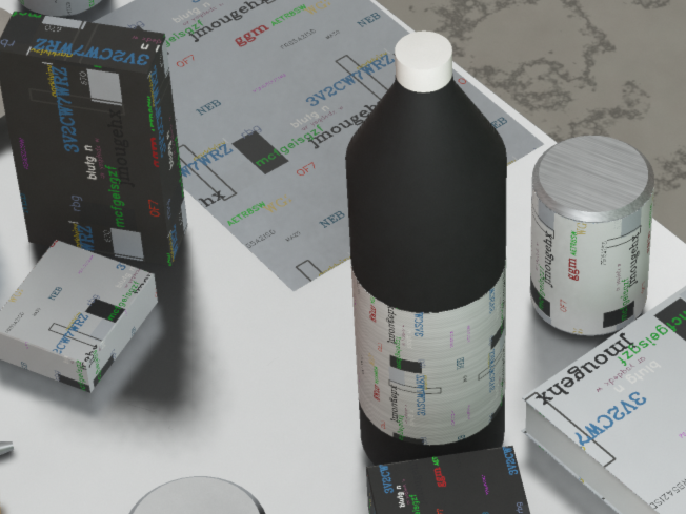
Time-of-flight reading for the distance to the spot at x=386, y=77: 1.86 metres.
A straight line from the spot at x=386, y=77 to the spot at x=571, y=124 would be 1.33 metres long.
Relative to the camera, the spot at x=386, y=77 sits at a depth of 1.86 metres.
